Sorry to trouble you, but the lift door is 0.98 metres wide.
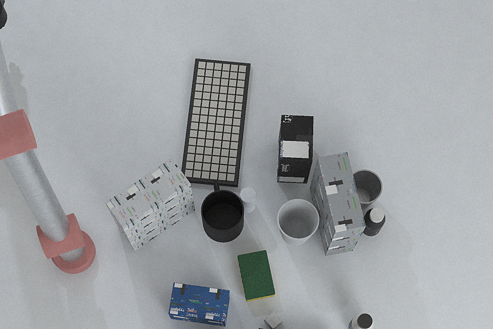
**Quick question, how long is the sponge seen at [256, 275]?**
~0.1 metres

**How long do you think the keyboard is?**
~0.3 metres

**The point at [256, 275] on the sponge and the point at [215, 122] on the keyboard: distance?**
~0.37 metres

